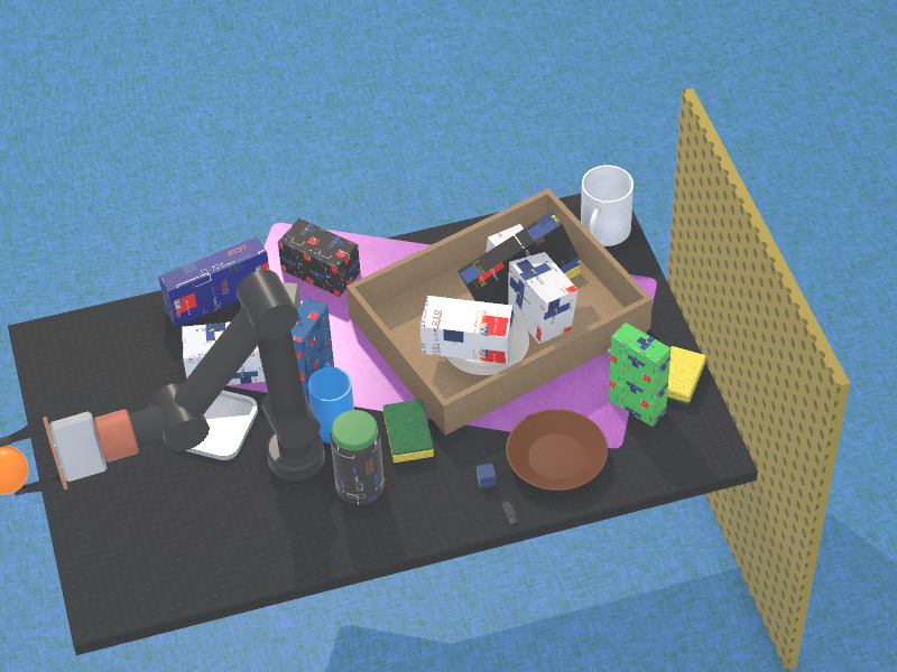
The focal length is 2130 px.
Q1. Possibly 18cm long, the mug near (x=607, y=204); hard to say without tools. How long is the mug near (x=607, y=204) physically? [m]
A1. 0.13 meters.

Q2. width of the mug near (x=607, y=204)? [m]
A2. 0.09 meters.

